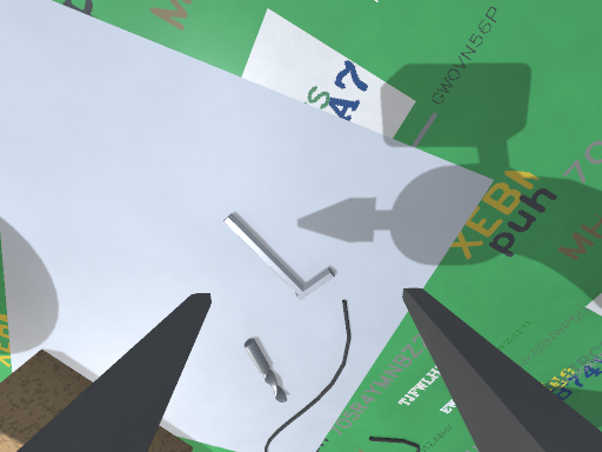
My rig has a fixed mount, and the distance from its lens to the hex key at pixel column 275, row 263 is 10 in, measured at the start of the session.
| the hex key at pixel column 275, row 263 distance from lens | 10 in. |
